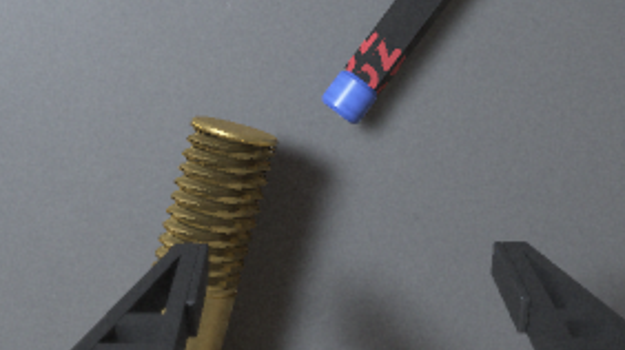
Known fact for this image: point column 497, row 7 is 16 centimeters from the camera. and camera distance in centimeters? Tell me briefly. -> That's given as 16 centimeters.
